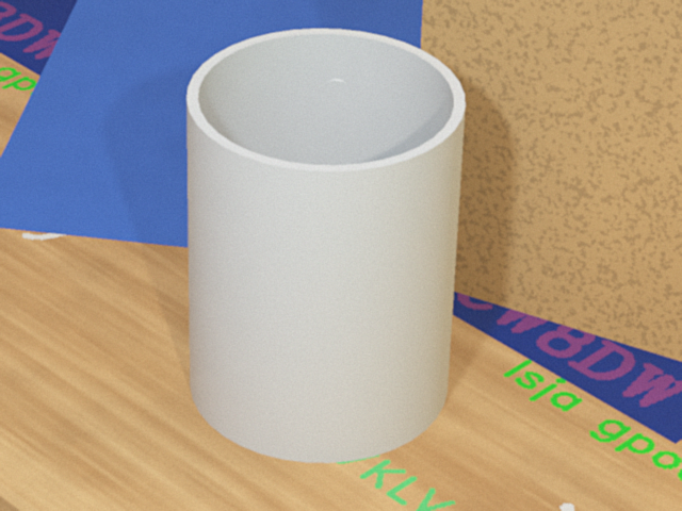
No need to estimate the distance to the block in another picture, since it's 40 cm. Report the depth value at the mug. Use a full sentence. The range from the camera to the mug is 67 cm.
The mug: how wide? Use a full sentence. The span of the mug from edge to edge is 7.4 cm.
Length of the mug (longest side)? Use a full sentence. Along its longest axis, the mug measures 12.3 cm.
